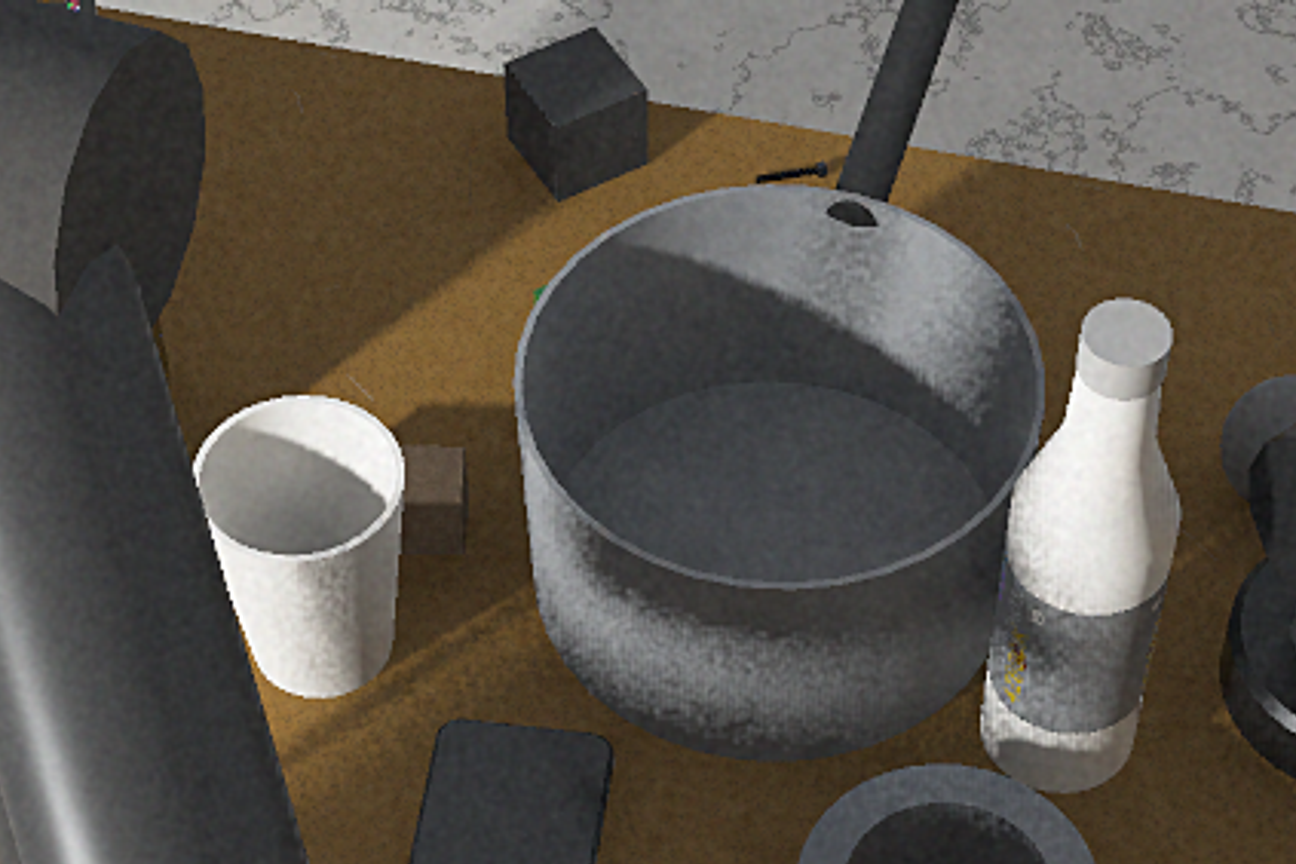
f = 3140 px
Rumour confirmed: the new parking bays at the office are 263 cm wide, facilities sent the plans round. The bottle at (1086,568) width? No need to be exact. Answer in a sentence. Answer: Edge to edge, the bottle at (1086,568) spans 6 cm.
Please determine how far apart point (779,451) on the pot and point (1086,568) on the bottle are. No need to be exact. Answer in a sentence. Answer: The straight-line distance between point (779,451) on the pot and point (1086,568) on the bottle is 24 cm.
